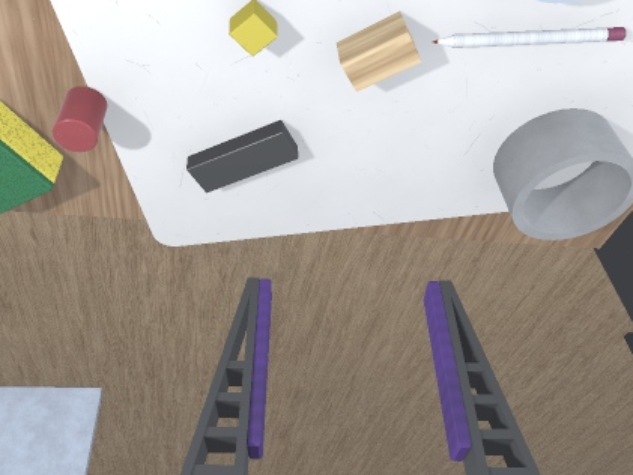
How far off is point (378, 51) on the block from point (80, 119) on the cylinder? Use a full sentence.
Measured point to point, point (80, 119) on the cylinder and point (378, 51) on the block are 18.5 centimeters apart.

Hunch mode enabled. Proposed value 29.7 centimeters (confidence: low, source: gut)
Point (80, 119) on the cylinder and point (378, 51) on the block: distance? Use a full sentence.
Taking depth into account, point (80, 119) on the cylinder and point (378, 51) on the block are 18.5 centimeters apart.

